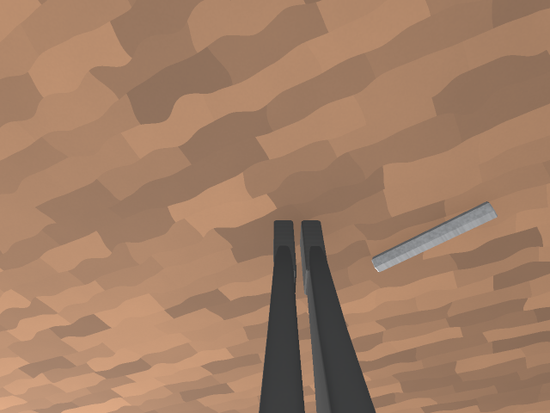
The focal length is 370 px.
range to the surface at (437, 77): 116 mm
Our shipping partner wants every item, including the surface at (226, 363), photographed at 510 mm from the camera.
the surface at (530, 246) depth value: 155 mm
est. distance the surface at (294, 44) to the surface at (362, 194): 61 mm
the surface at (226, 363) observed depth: 214 mm
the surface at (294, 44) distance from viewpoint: 112 mm
